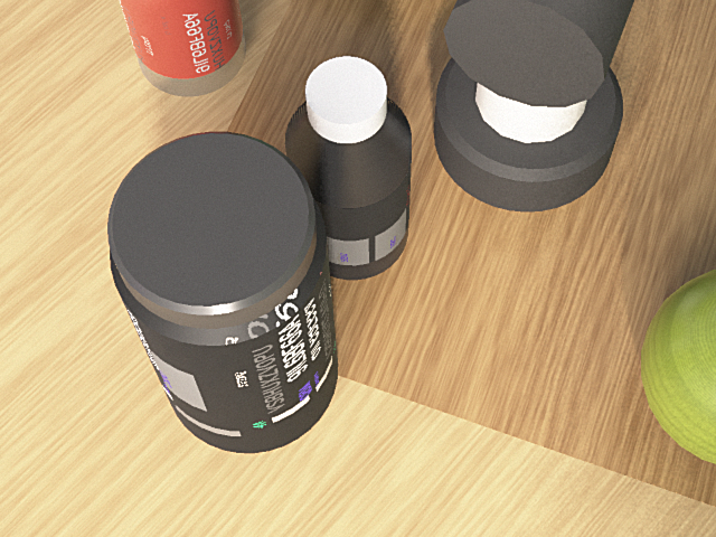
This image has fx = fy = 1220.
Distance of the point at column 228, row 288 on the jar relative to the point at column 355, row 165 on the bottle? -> approx 101 mm
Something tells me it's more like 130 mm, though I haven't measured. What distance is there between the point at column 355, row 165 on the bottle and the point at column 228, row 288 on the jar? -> Straight line: 101 mm.
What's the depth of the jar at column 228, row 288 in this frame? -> Its depth is about 380 mm.
